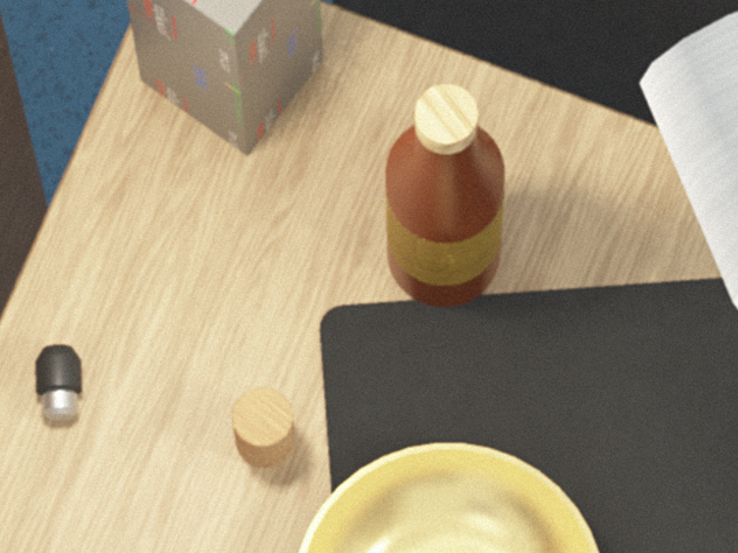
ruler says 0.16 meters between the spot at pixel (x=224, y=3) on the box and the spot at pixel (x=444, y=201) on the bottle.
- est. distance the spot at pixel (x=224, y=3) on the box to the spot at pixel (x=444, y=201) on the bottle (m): 0.16
